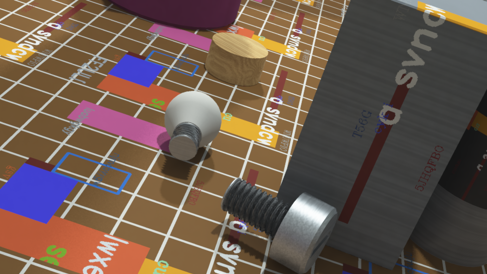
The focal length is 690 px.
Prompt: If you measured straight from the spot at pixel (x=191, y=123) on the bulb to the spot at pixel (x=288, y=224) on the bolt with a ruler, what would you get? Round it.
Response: The distance is about 10 cm.

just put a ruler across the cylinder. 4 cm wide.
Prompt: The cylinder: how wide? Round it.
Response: 4 cm, as you mentioned.

